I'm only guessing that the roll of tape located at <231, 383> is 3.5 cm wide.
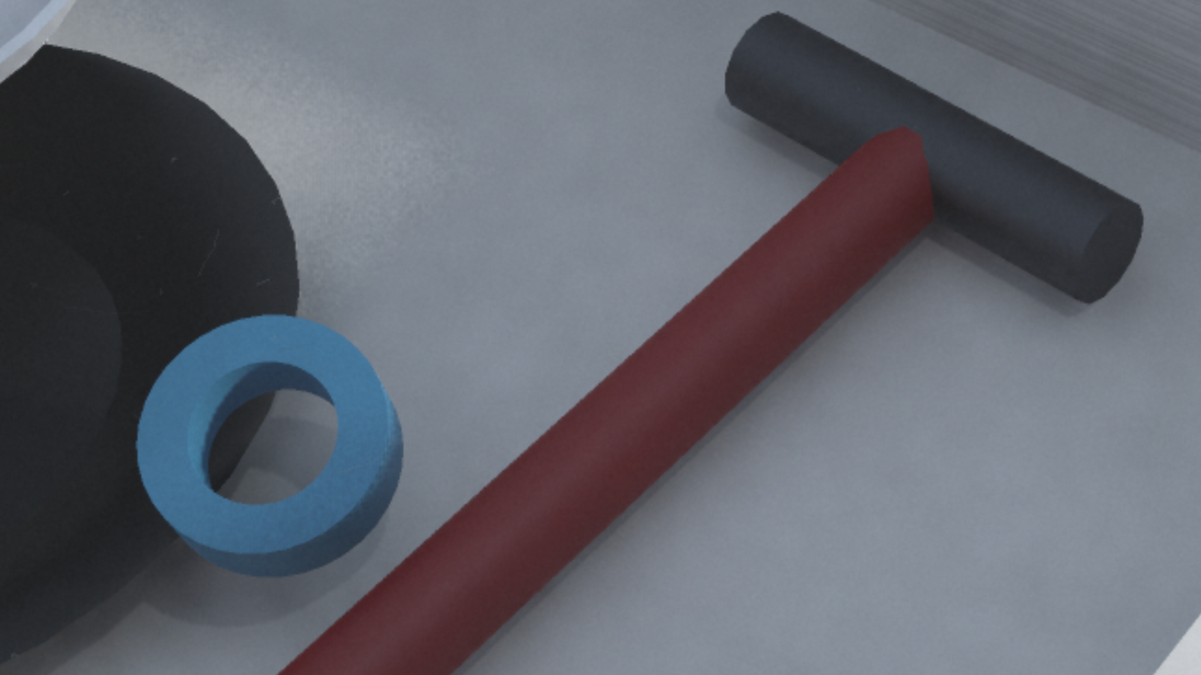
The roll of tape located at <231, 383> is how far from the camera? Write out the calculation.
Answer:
Actual size ≈ 5.2 cm
Edges: (170, 522), (372, 370)
Size in pixels = √((372 − 170)² + (522 − 370)²) = 253 px
Focal length ≈ 3050 px
Distance = focal length × actual size / size in pixels = 3050 × 5.2 / 253 = 62.7 cm
